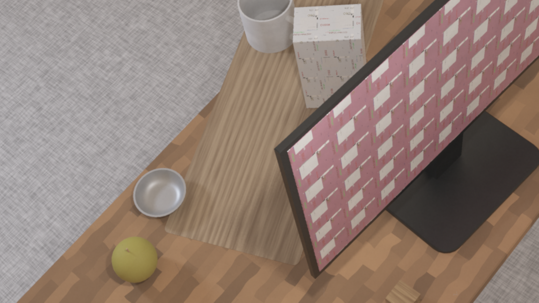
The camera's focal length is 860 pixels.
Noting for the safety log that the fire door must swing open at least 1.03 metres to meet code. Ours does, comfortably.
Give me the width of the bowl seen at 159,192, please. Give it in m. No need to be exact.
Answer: 0.08
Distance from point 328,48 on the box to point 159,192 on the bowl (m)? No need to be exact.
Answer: 0.34
